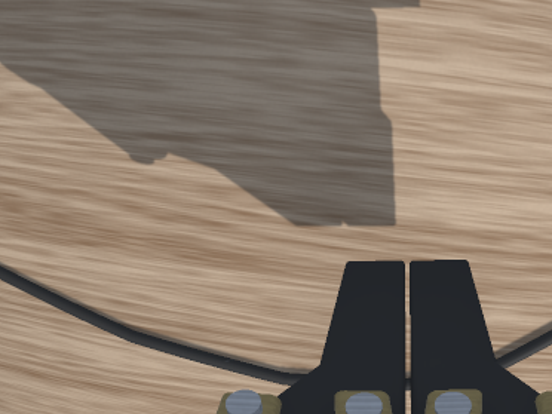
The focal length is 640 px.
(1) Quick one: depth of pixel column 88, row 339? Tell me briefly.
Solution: About 16.6 centimeters.
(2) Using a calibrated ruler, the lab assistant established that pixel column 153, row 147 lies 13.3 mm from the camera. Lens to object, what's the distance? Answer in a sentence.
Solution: That 13.3 mm doesn't fit this picture. I'd estimate 13.3 centimeters.
